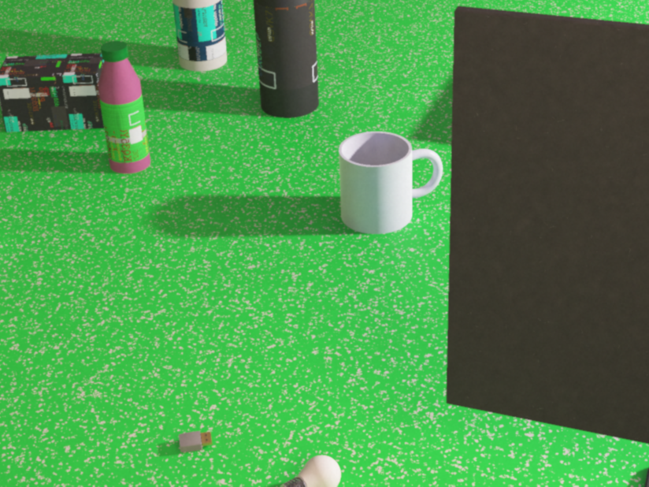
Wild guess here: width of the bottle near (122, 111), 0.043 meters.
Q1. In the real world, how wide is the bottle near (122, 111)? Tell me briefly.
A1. The physical width of the bottle near (122, 111) comes out to 0.047 meters.

